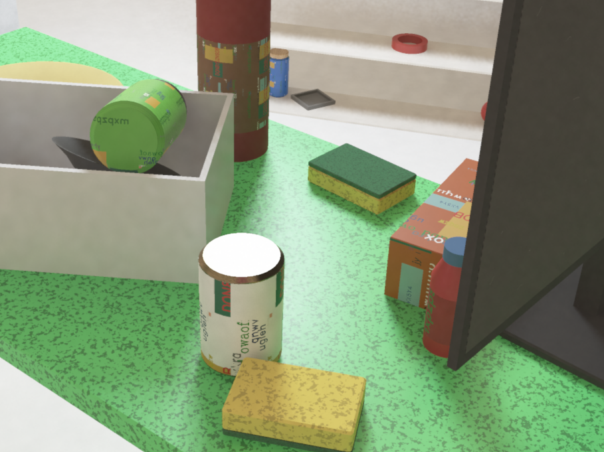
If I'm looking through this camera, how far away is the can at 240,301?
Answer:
0.796 m
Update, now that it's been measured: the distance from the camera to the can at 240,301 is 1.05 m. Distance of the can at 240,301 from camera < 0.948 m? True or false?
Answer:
false
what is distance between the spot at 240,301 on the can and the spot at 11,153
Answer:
0.61 m
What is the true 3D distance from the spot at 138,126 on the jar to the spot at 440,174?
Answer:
2.468 m
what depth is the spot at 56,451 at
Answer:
2.325 m
